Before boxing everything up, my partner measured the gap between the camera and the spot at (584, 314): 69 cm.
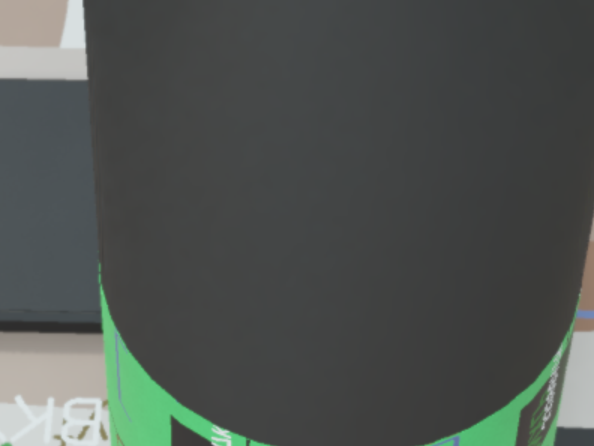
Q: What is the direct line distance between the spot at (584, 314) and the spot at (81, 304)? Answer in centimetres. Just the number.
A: 12.5
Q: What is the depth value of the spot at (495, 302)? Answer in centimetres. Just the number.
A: 45.6
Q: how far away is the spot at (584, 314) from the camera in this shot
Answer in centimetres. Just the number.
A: 69
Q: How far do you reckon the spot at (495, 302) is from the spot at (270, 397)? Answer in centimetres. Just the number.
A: 4.3
